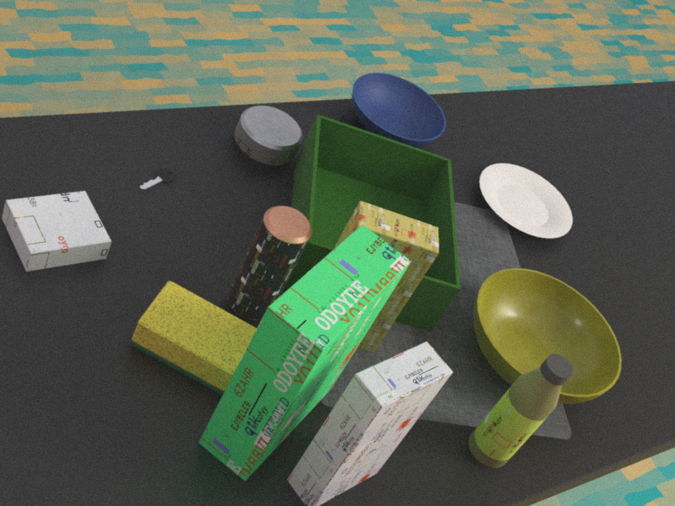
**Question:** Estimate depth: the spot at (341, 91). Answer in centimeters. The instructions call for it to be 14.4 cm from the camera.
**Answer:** Roughly 295.8 cm.

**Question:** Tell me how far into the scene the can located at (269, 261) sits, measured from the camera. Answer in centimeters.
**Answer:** 105 cm or so.

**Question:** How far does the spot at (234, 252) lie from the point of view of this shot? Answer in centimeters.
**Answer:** Depth: 117.8 cm.

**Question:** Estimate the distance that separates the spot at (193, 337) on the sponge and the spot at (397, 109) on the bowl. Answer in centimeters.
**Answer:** Approximately 60.9 cm.

